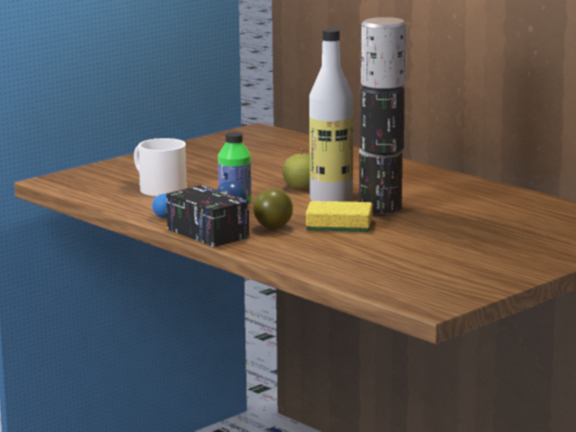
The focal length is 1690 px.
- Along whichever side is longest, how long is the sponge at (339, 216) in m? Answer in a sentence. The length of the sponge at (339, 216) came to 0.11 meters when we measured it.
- The stated value is 0.11 meters.
